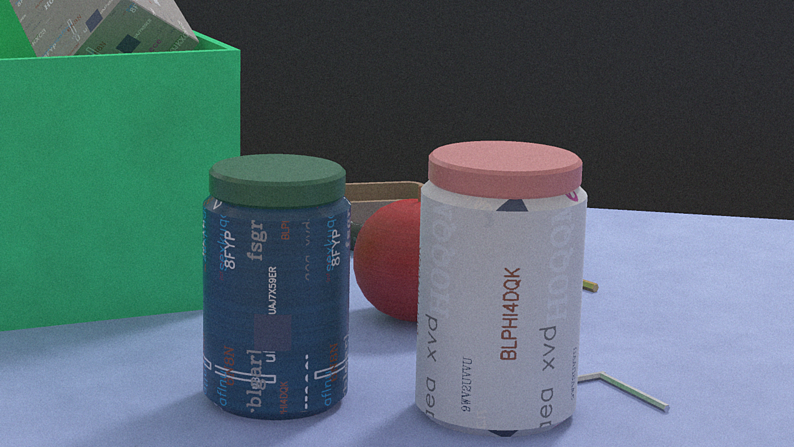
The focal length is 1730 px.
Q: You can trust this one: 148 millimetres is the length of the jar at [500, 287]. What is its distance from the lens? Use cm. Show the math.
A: Actual size ~ 14.8 cm (given)
Edge pixels: (494, 436), (506, 141)
Size in the image = sqrt((506 - 494)**2 + (436 - 141)**2) = 295 px
Distance from the camera = focal length * actual size / size in the image = 1730 * 14.8 / 295 = 86.8 cm
